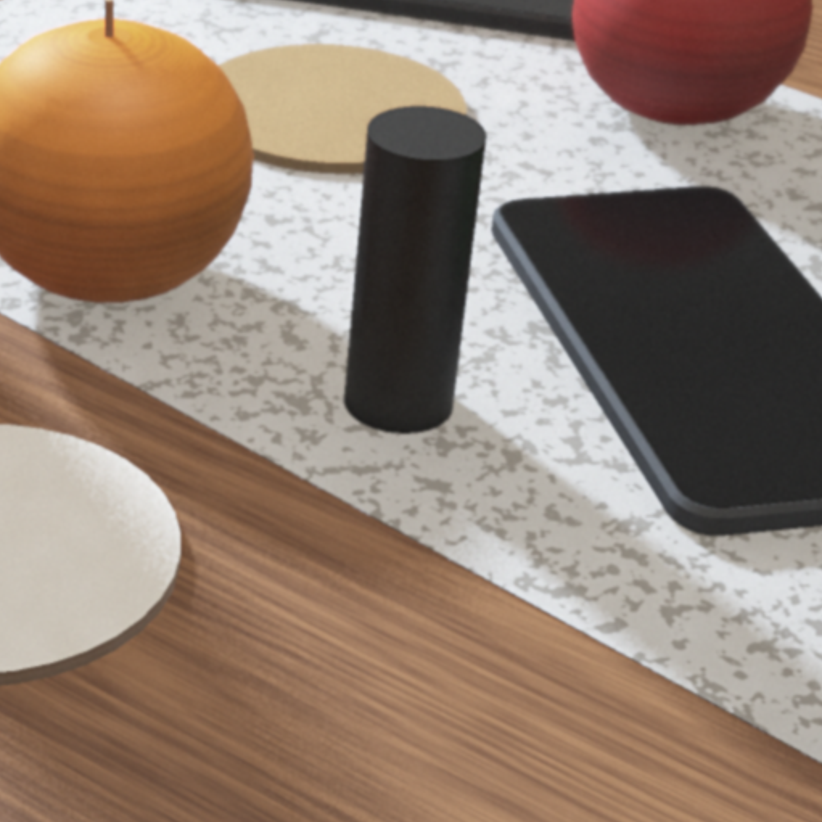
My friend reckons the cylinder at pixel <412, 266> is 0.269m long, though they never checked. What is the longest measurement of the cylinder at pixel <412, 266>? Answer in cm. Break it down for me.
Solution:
Distance ≈ 51.5 cm
Edge pixels: (390, 431), (430, 107)
Size in the image = √((430 − 390)² + (431 − 107)²) = 326 px
Focal length ≈ 2100 px
True size = distance × size in the image / focal length = 51.5 × 326 / 2100 = 8.0 cm
